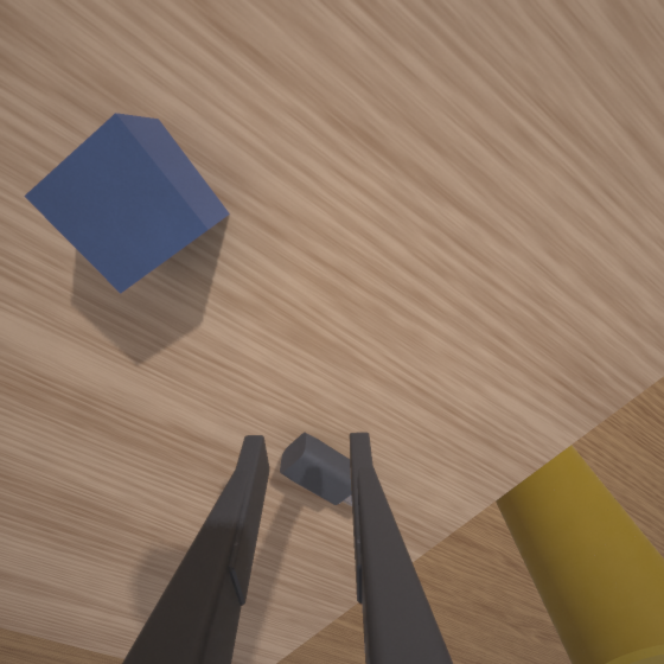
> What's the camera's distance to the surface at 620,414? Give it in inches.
Looks like 40.9 inches.
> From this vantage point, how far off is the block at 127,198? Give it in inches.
Estimated at 3.3 inches.
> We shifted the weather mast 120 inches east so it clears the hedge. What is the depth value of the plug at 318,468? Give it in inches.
It's about 5.4 inches away.
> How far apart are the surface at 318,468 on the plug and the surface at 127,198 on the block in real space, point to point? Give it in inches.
roughly 4.2 inches
